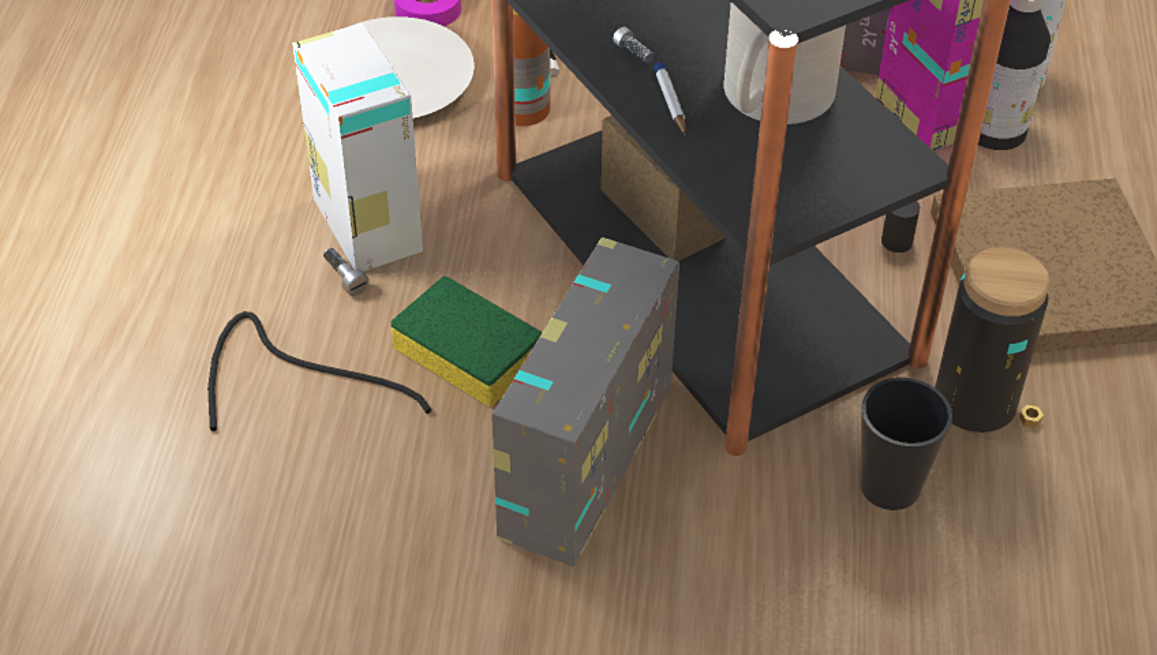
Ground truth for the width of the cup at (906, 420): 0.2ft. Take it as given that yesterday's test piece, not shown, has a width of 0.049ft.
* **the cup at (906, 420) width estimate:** 0.2ft
